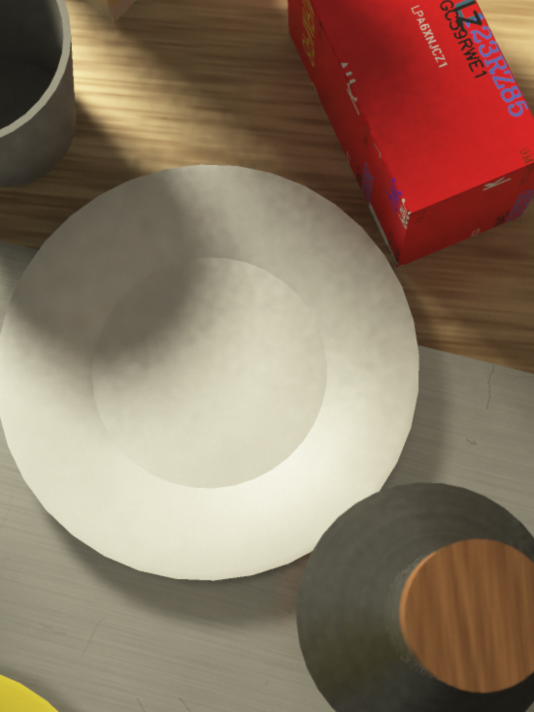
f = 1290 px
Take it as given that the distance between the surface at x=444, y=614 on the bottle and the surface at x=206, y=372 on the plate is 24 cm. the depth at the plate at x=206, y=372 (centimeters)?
42.3 cm
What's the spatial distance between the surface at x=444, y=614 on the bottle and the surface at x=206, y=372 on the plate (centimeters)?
24 cm
